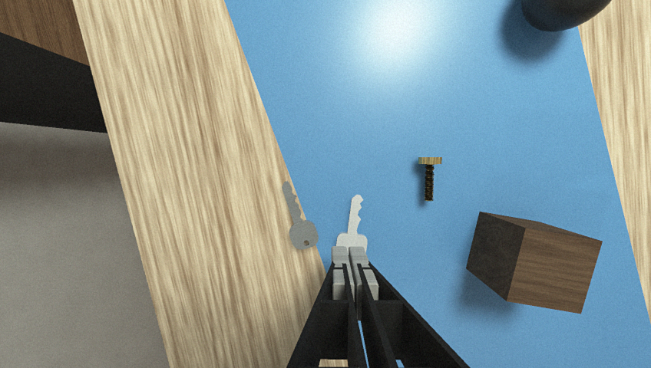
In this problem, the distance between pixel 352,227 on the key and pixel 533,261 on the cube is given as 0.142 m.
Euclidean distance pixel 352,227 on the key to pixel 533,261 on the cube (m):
0.142
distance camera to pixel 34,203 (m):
0.601
